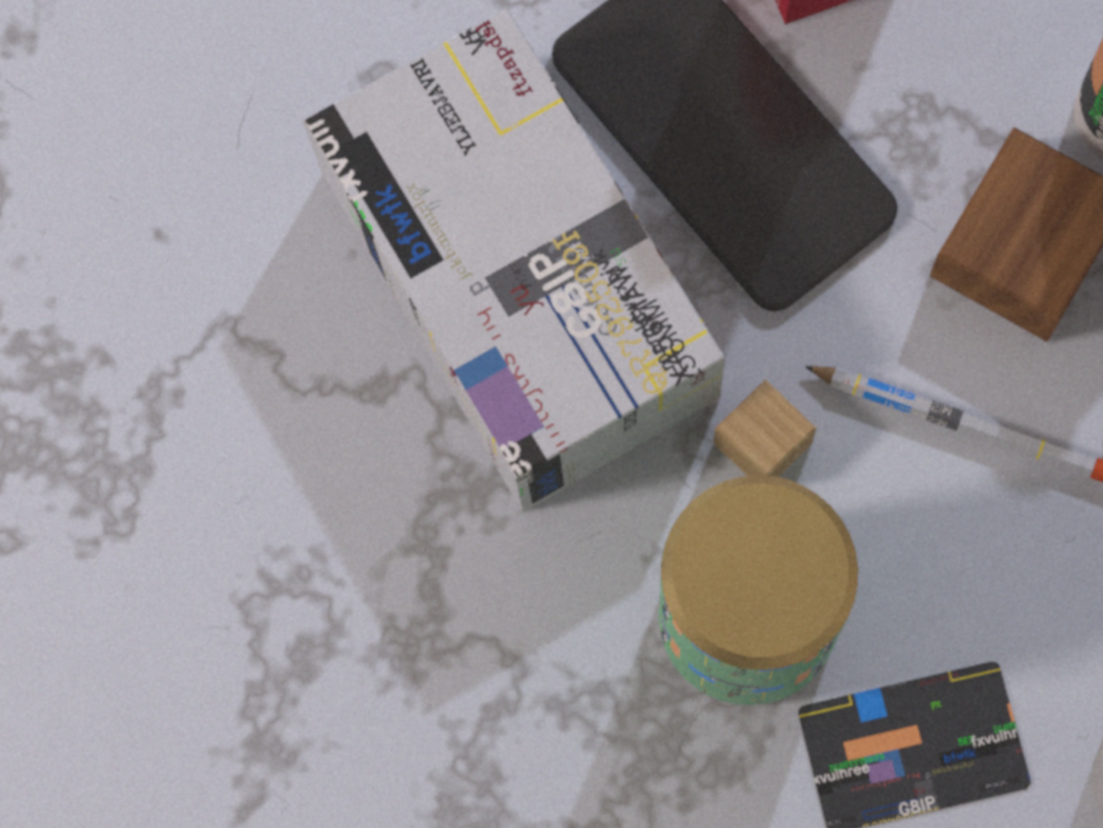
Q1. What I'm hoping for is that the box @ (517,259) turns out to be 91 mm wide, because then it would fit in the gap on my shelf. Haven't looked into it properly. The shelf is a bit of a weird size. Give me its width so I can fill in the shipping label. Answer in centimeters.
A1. 10.1cm

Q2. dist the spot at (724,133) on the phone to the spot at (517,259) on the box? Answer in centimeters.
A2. 12.8cm

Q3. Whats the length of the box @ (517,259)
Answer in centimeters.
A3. 18.4cm

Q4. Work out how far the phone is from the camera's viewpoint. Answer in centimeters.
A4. 108.2cm

